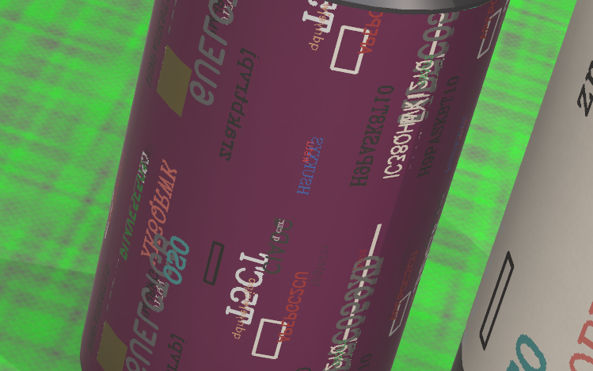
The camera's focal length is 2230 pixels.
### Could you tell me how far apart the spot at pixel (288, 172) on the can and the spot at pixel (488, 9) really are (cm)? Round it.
5 centimetres

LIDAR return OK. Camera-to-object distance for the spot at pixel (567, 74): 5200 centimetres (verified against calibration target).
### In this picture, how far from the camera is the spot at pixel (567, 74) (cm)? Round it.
That 5200 centimetres doesn't fit this picture. I'd estimate 41 centimetres.

